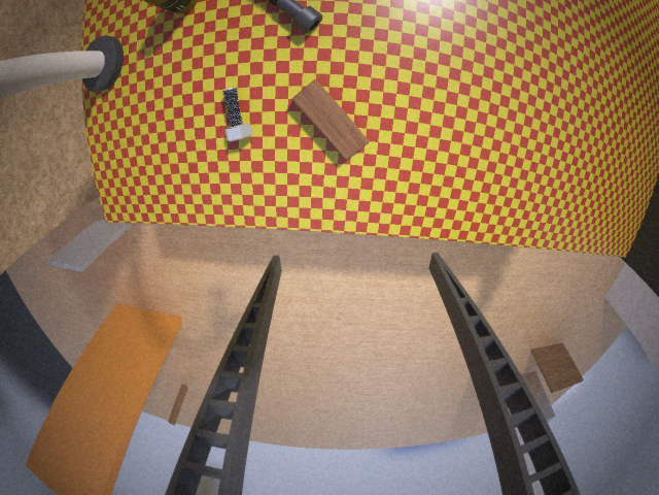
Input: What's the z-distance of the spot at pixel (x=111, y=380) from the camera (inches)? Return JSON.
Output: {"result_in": 45.7}
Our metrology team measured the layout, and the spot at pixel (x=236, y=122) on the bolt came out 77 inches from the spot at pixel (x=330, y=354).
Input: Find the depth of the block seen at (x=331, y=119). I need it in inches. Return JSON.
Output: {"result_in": 11.7}
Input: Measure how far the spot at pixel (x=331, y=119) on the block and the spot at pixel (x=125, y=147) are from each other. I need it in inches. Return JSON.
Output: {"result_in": 13.5}
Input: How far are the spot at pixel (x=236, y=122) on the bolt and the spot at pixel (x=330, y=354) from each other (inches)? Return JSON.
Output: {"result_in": 77}
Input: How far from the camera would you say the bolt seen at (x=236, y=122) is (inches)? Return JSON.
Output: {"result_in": 11.8}
